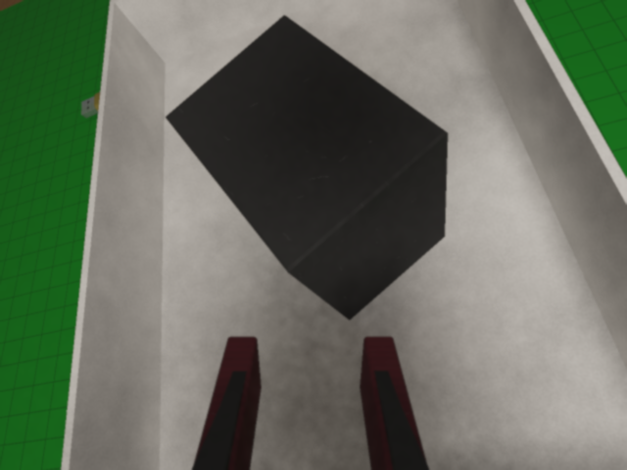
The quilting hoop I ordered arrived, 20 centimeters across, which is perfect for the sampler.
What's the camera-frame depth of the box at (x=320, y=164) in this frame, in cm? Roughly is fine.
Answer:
11 centimeters.
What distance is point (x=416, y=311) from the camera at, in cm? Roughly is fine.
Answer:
16 centimeters.
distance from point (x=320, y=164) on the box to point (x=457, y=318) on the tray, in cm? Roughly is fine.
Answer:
9 centimeters.
